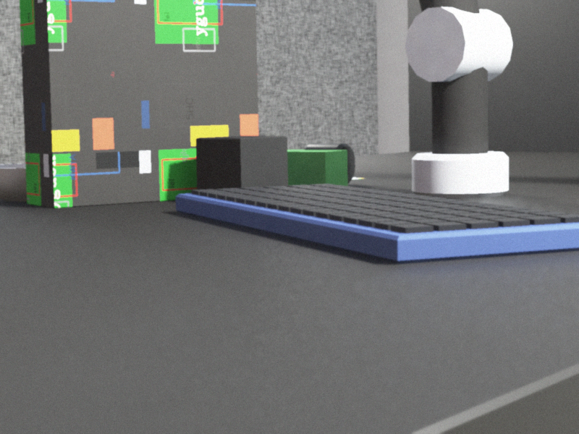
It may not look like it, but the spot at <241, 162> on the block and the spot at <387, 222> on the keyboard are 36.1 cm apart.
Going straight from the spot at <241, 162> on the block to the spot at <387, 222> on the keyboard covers 36.1 cm.
